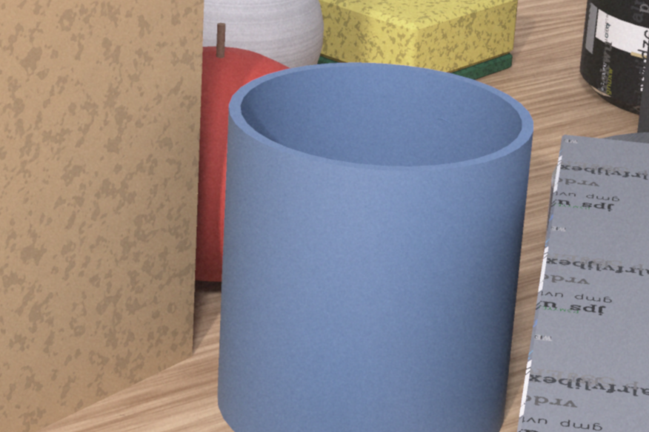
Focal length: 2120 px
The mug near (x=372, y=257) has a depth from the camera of 0.521 m.
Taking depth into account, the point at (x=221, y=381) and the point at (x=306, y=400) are 0.037 m apart.
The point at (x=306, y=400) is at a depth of 0.54 m.
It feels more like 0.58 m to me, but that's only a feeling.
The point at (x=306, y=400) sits 0.54 m from the camera.
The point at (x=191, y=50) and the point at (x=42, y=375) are 0.094 m apart.
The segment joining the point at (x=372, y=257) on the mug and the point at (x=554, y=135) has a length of 0.272 m.
